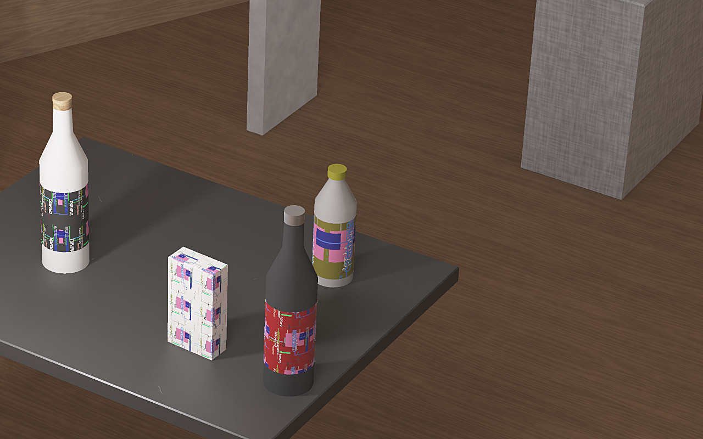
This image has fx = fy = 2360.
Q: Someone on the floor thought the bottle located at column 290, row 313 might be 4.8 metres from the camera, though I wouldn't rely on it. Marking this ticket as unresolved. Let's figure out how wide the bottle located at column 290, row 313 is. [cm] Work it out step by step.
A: Distance ≈ 345.2 cm
Edges: (265, 300), (316, 301)
Apparent size = √((316 - 265)² + (301 - 300)²) = 51 px
Actual size = distance · apparent size / focal length = 345.2 · 51 / 2360 = 7.5 cm
